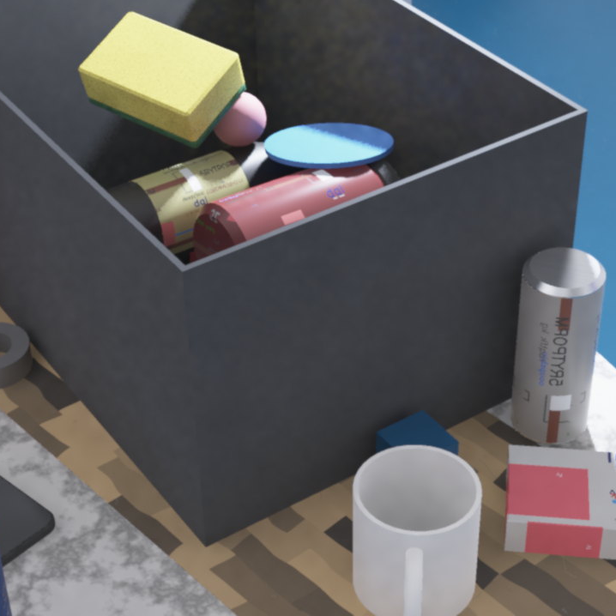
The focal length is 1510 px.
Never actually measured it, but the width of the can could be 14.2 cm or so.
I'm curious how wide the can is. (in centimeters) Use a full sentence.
The width across the can works out to 5.2 cm.
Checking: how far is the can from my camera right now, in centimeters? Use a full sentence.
The can is at a depth of 98.4 cm.
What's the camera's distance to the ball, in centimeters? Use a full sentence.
The distance from the camera to the ball is 109.5 cm.
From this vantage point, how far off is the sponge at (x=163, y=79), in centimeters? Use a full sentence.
Relative to the camera, the sponge at (x=163, y=79) sits at a depth of 106.9 cm.
